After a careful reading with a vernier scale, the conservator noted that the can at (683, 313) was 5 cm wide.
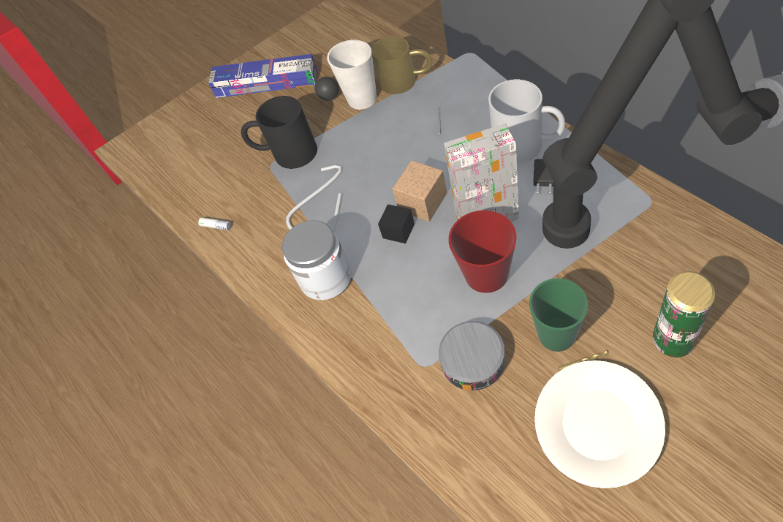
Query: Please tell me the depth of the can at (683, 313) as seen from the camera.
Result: 75.7 cm.
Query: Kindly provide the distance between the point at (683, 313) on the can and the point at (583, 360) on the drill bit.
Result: 15.9 cm.
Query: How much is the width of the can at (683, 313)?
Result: 5 cm.
